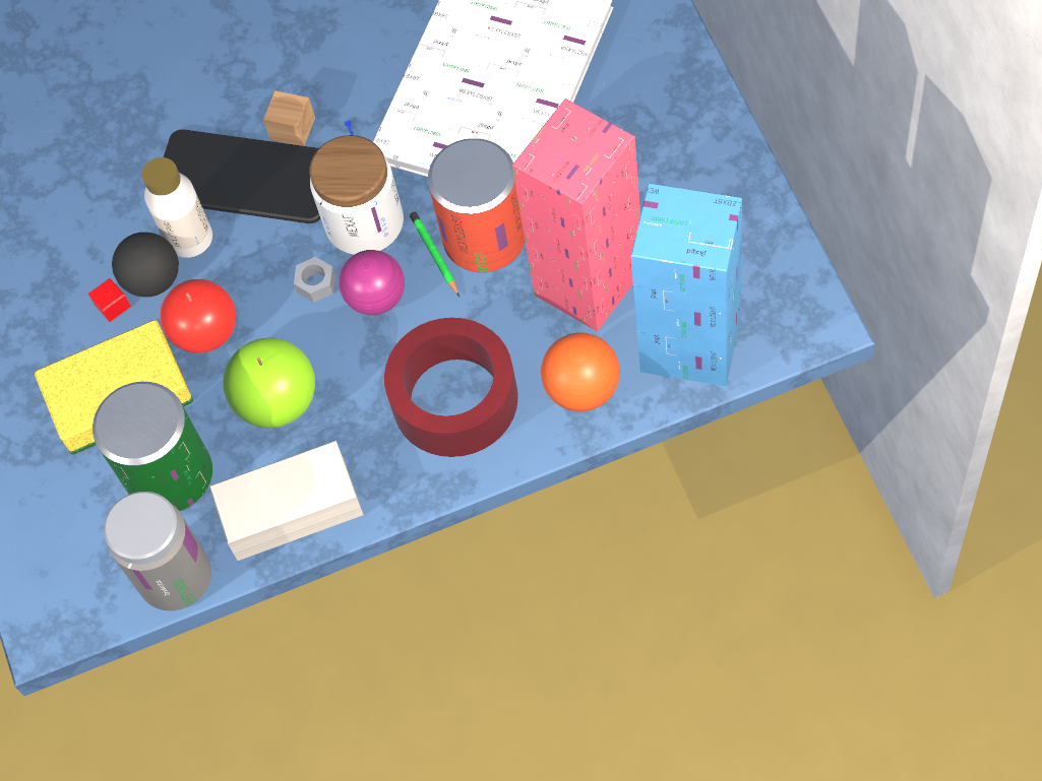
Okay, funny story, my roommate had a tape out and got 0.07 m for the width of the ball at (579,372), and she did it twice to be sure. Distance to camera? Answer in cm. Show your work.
Physical size = 7.0 cm, as given
Edges: (541, 372), (619, 372)
Apparent size = 619 - 541 = 78 px
Focal length ≈ 2090 px
Distance = focal length · physical size / apparent size = 2090 · 7.0 / 78 = 187.6 cm
